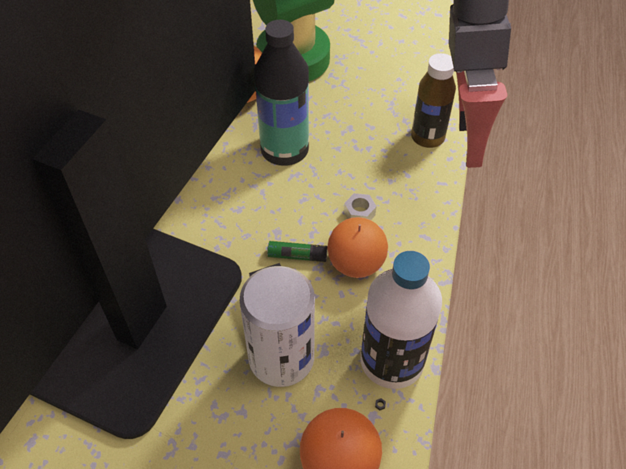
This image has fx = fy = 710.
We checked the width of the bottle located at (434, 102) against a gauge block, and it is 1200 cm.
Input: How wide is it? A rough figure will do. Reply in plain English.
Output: It looks closer to 4 cm, so I'd double-check that 1200 cm.
